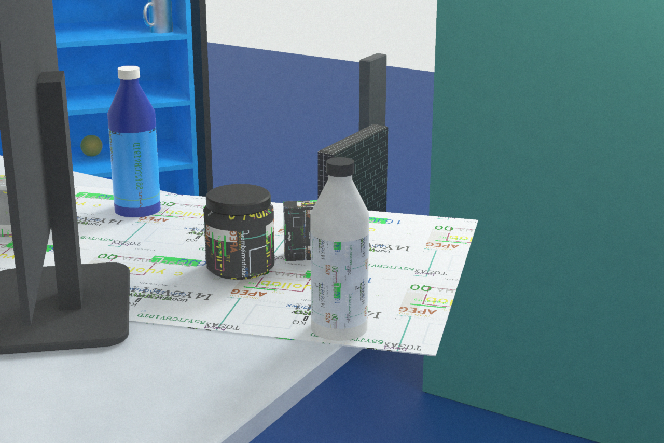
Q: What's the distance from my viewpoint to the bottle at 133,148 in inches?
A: 60.1
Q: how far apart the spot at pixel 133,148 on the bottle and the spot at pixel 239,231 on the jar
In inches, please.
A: 11.2
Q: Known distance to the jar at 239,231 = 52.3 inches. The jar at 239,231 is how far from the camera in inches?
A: 52.3
